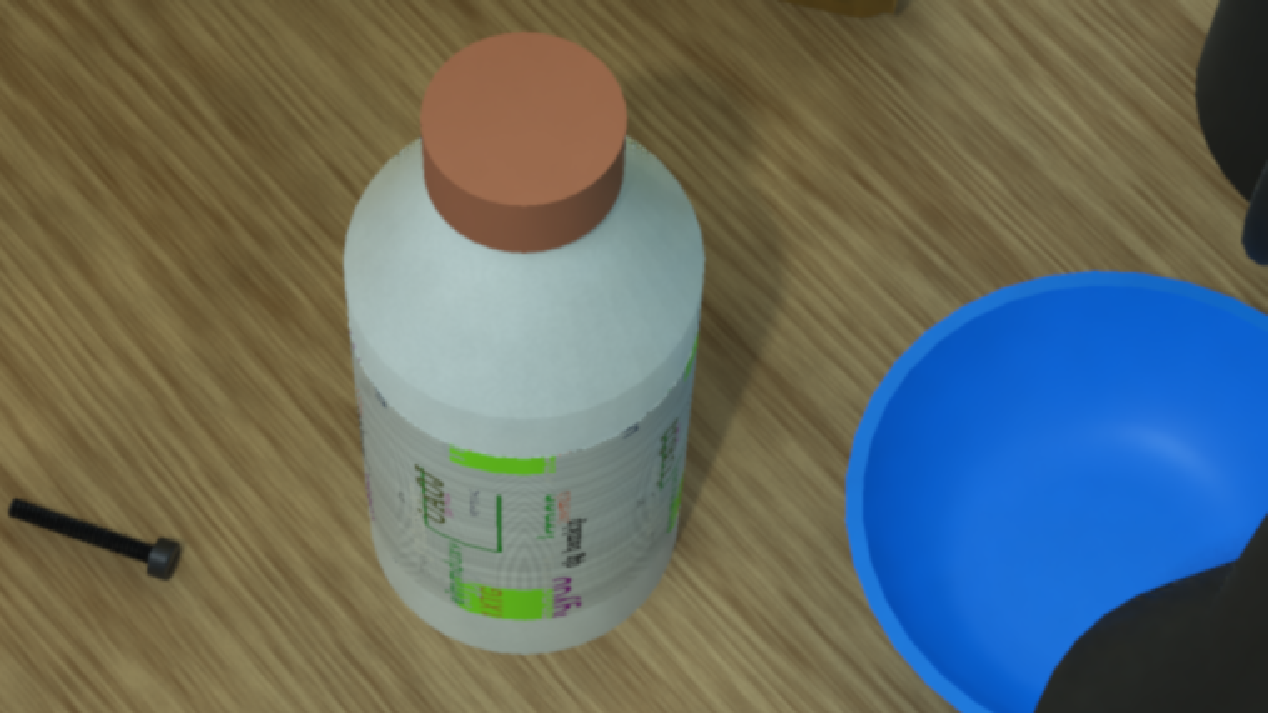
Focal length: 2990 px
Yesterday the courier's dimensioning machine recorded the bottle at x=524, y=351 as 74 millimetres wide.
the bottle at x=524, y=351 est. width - 74 millimetres
